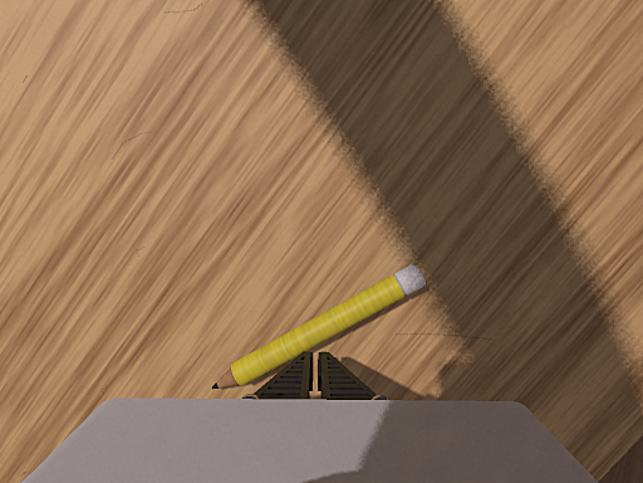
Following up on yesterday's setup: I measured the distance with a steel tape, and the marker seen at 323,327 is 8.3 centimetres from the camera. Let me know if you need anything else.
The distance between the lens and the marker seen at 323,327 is 8.3 centimetres.
